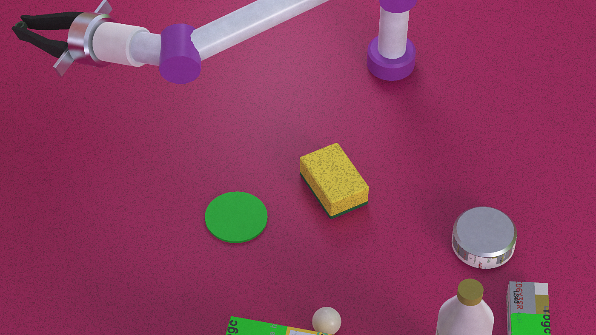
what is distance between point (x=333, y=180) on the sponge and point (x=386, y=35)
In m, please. 0.25 m.
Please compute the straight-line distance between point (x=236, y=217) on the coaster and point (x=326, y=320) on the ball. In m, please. 0.23 m.
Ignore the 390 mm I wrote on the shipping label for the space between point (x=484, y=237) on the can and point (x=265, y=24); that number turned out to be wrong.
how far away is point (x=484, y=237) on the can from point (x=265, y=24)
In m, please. 0.4 m.
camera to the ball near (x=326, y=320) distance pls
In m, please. 2.04 m.
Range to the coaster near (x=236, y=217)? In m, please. 2.18 m.
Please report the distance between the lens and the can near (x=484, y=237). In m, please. 2.13 m.
